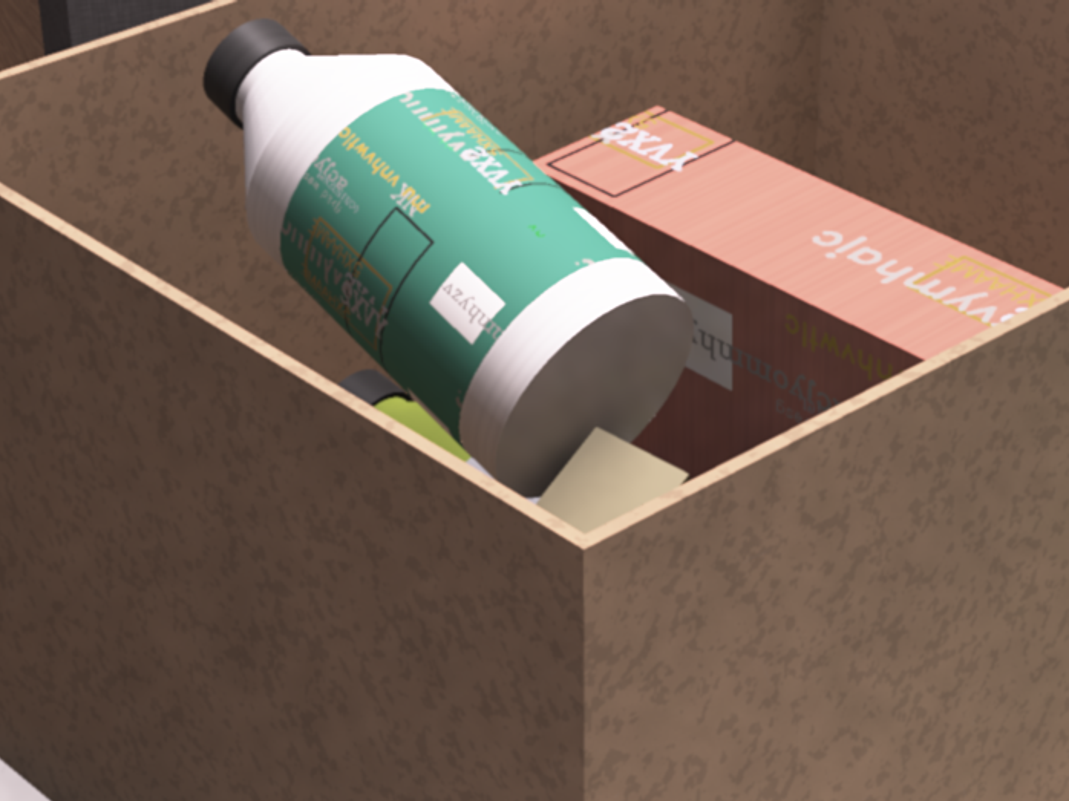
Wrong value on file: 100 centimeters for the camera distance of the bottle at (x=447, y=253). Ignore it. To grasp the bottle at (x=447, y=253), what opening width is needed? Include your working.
Depth ≈ 74.7 cm
Edge pixels: (341, 326), (519, 148)
Size in the image = √((519 - 341)² + (326 - 148)²) = 252 px
Focal length ≈ 2770 px
True size = depth × size in the image / focal length = 74.7 × 252 / 2770 = 6.8 cm
